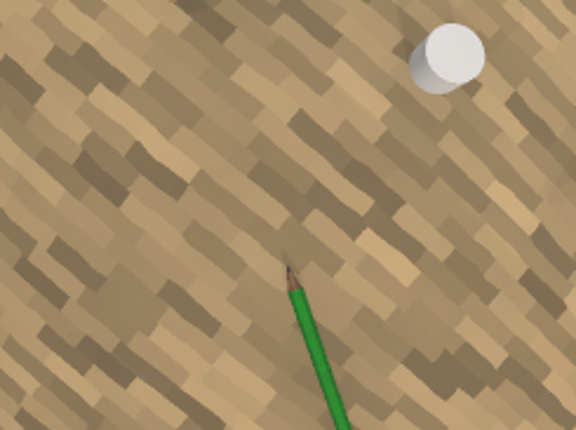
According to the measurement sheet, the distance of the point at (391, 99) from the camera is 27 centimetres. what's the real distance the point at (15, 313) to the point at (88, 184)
8.6 centimetres
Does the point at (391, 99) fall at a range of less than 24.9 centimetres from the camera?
nope
